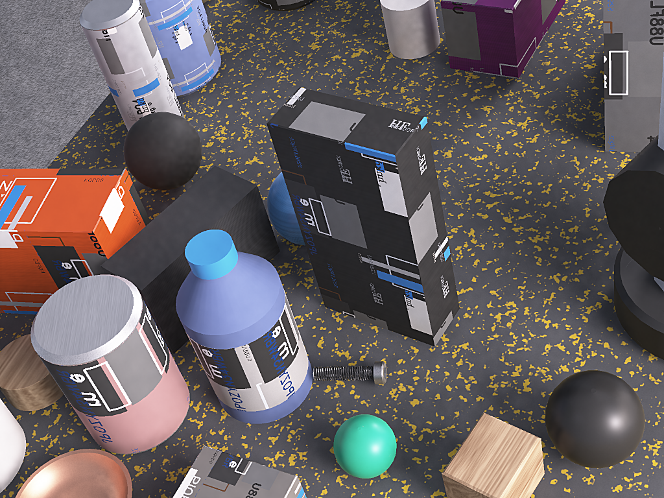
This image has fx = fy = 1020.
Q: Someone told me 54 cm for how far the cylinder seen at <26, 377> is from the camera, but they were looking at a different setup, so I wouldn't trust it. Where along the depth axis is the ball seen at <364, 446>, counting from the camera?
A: roughly 62.3 cm
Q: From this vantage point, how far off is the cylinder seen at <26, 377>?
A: roughly 73.1 cm
